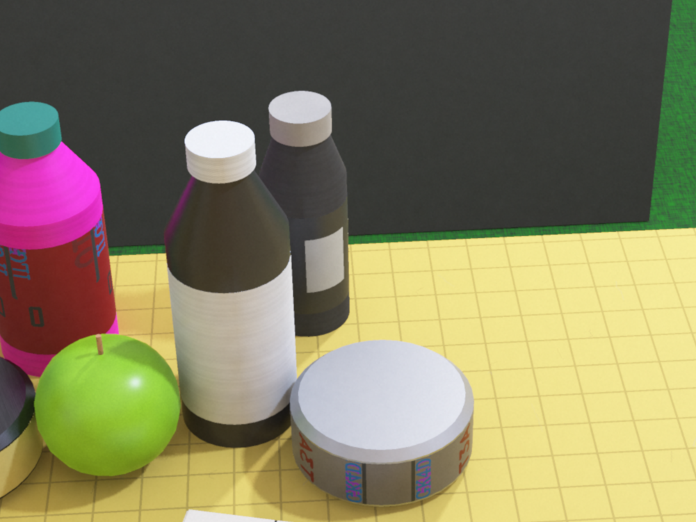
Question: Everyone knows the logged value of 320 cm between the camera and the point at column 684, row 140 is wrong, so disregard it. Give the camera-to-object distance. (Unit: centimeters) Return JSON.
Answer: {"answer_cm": 245.3}

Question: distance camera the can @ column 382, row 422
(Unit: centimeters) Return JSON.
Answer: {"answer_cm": 75.1}

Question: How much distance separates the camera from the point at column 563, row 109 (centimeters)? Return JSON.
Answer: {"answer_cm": 216.8}

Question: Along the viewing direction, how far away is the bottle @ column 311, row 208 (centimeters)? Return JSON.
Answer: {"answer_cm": 81.1}

